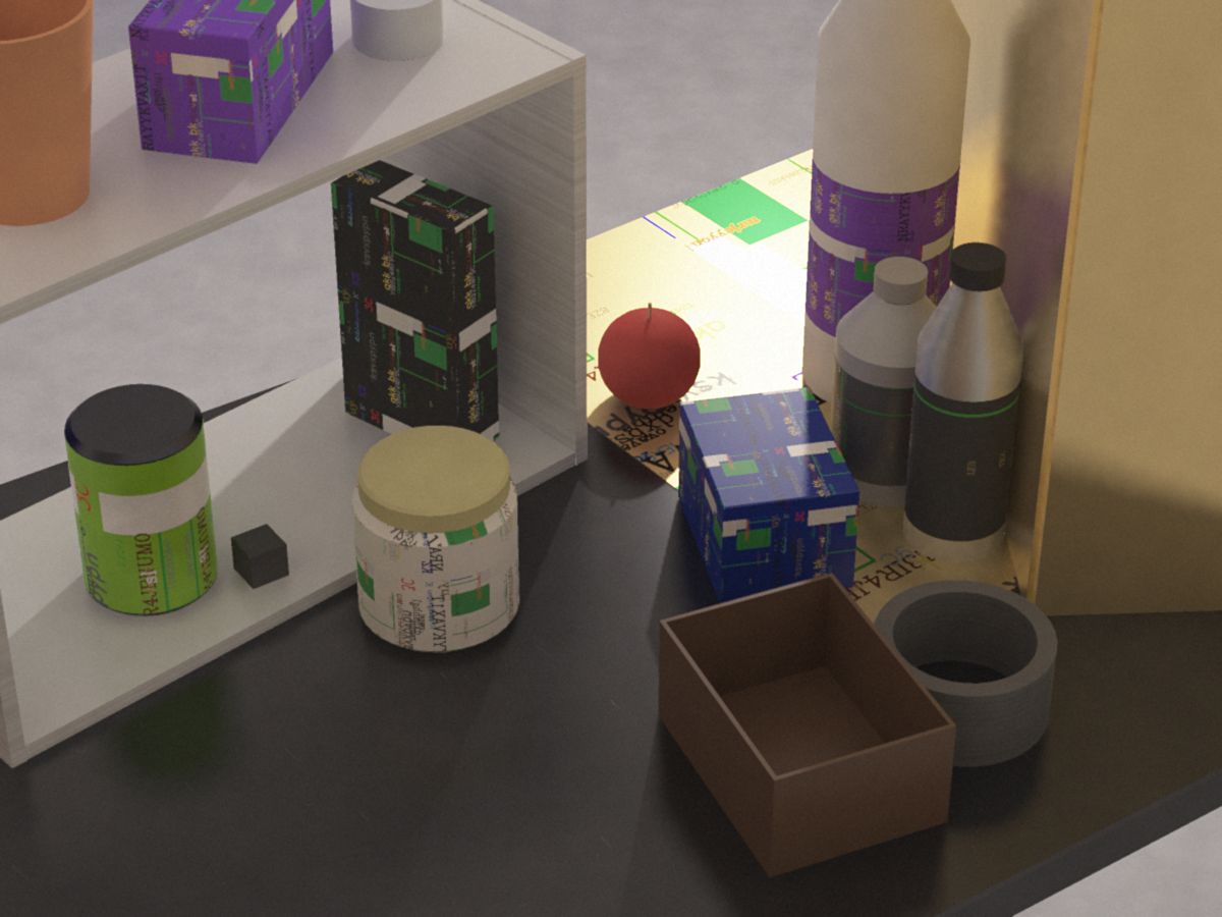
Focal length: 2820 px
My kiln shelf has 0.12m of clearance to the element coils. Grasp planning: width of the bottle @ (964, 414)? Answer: Approximately 0.06m.
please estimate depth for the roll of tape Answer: Depth: 1.52m.
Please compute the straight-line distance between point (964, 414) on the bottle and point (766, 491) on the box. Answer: It's about 0.12m.
